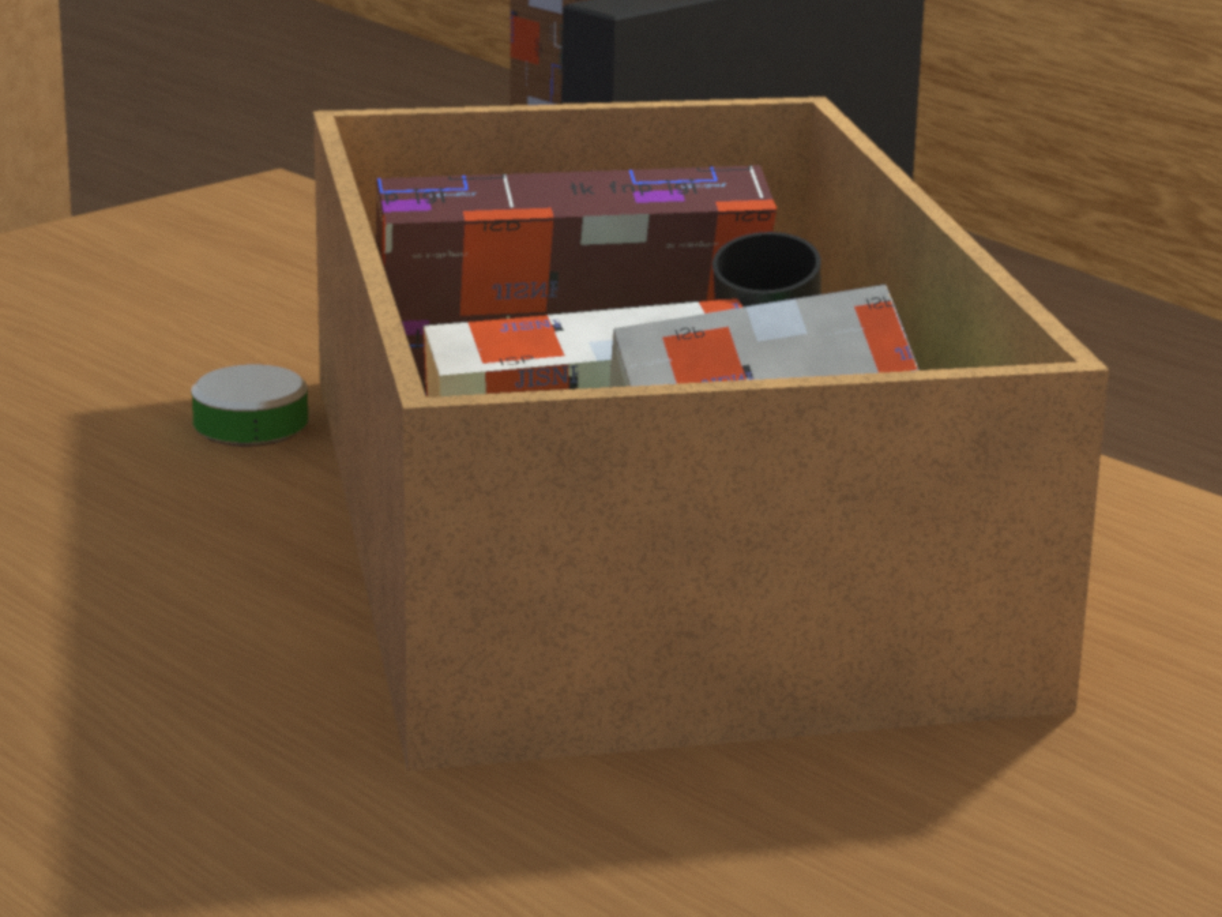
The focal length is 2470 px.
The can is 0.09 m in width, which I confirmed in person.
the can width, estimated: 0.09 m.
